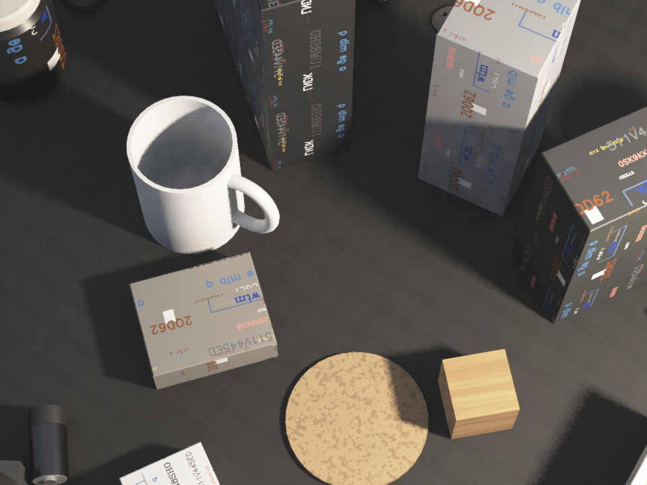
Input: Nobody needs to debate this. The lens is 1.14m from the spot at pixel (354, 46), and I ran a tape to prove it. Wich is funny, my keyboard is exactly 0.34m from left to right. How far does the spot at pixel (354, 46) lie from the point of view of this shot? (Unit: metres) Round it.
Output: 1.14
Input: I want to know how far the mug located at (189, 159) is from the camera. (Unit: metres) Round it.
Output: 1.09
